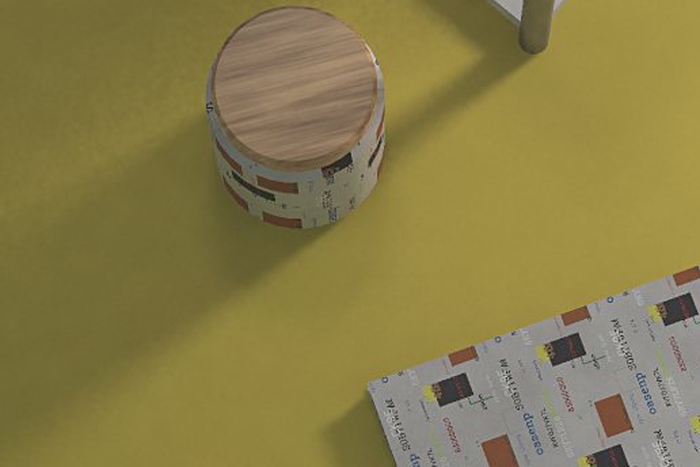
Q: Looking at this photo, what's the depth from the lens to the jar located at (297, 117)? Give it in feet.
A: Approximately 5.3 feet
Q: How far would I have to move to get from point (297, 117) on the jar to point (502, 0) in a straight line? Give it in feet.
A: Approximately 0.6 feet
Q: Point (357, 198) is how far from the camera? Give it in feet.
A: Approximately 5.6 feet
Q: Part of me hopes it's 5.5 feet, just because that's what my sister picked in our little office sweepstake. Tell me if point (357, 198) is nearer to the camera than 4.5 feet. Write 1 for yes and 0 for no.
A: 0
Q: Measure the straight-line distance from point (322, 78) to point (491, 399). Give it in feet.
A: Approximately 0.6 feet
